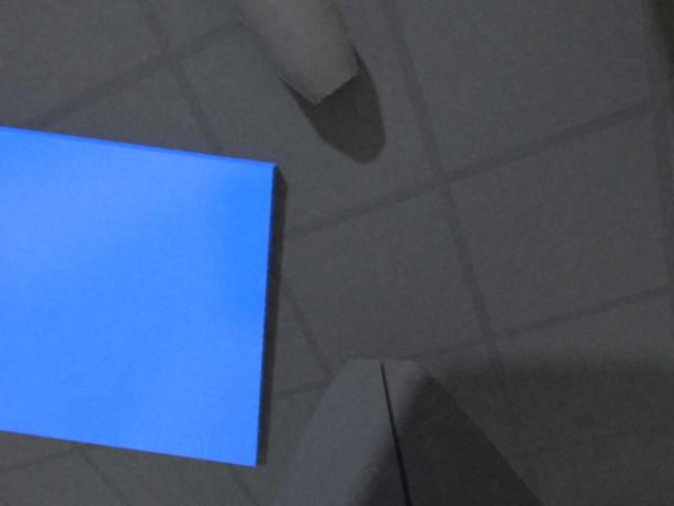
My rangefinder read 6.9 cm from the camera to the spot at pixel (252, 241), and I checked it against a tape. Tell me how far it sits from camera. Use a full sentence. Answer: The spot at pixel (252, 241) sits 6.9 cm from the camera.
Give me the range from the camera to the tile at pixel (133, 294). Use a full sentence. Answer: The tile at pixel (133, 294) has a depth from the camera of 7.5 cm.
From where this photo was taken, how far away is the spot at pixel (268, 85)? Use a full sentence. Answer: Seen from the camera, the spot at pixel (268, 85) lies at a depth of 6.2 cm.
